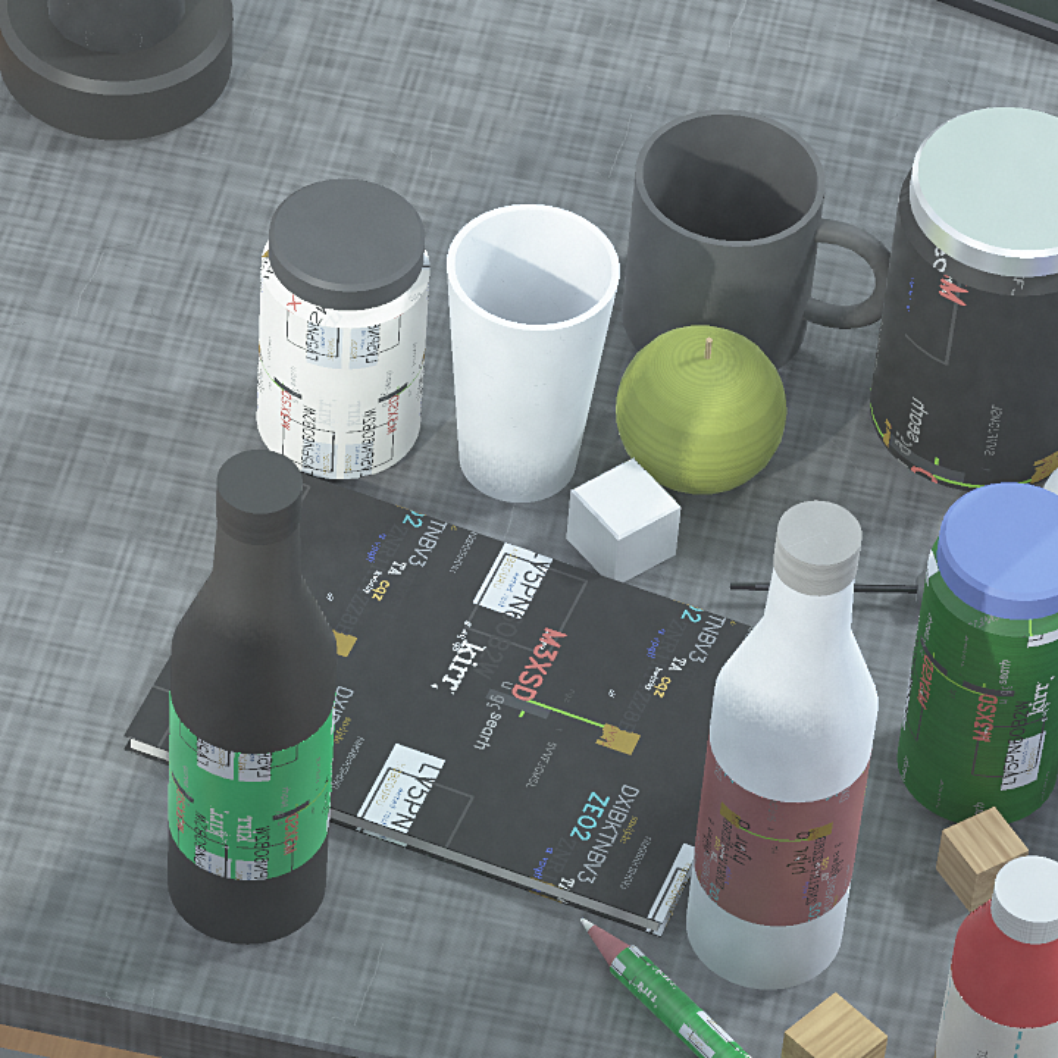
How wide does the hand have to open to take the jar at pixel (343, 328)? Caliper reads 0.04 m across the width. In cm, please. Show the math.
Actual size = 4.0 cm, as given
There's nothing to calculate: the width is 4.0 cm.
